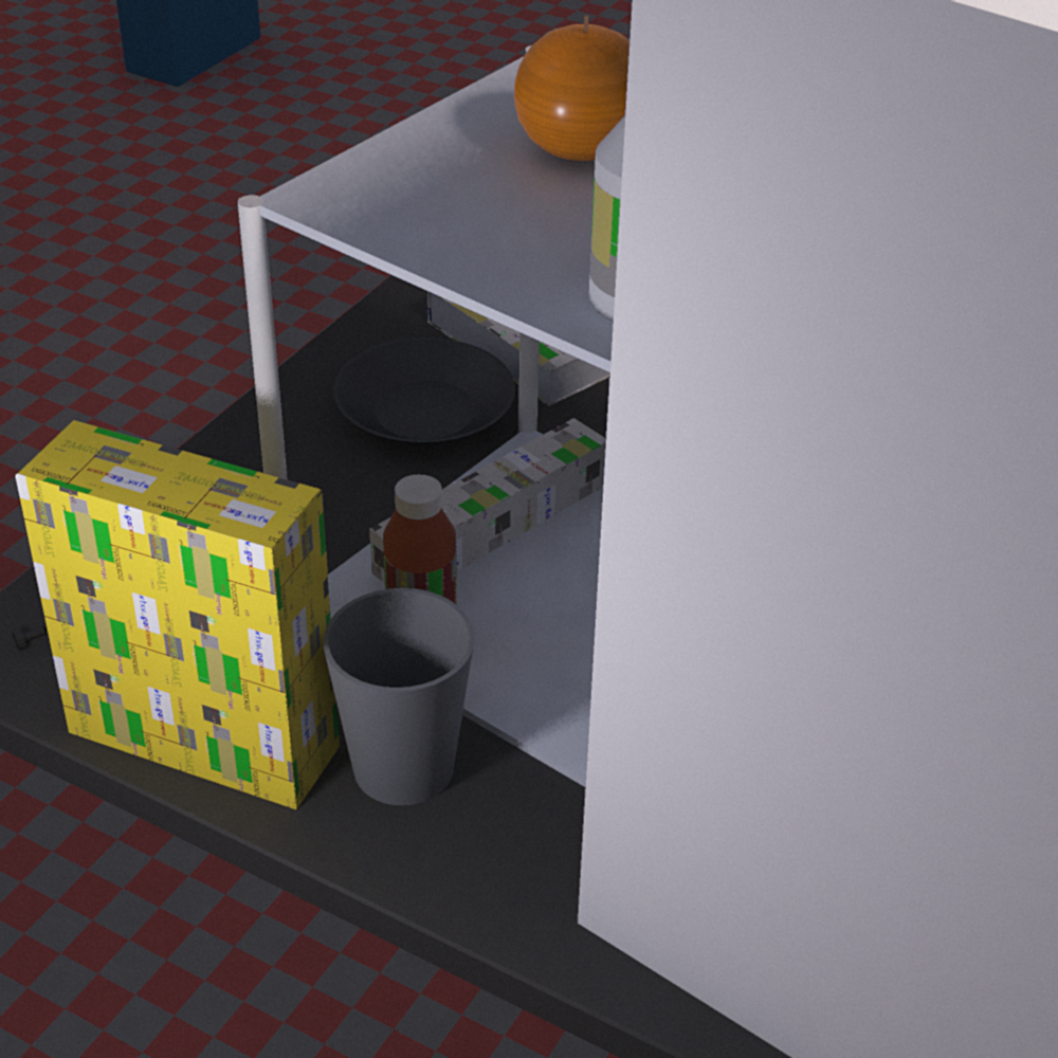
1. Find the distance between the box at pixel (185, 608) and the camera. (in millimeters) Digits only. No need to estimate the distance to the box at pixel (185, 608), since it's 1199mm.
1199
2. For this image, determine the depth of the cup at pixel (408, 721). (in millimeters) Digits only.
1222
